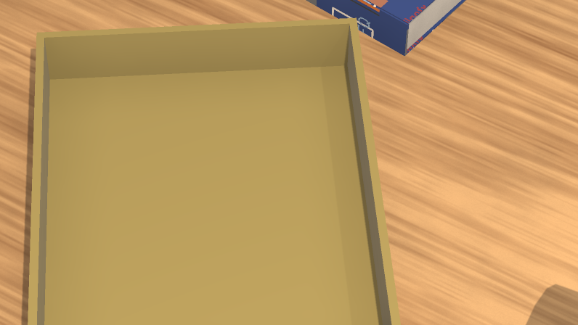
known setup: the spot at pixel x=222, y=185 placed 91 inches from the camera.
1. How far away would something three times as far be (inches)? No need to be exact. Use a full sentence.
Going by the figure you gave, it's 273 inches.
